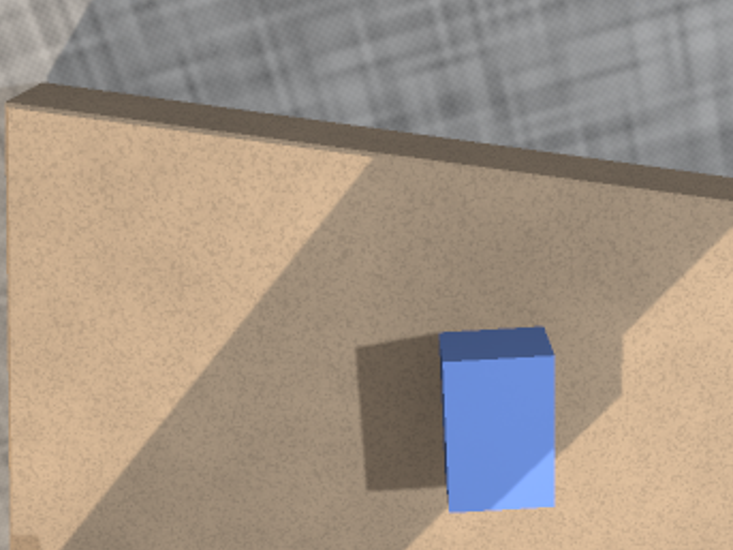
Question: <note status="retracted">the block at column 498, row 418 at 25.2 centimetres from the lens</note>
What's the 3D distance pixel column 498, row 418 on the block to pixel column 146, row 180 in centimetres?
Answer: Approximately 8.2 centimetres

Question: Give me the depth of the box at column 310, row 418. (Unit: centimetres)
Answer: Approximately 21 centimetres

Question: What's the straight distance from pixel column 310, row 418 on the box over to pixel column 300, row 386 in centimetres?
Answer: Approximately 0.8 centimetres

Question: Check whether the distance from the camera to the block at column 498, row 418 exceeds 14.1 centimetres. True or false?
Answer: True

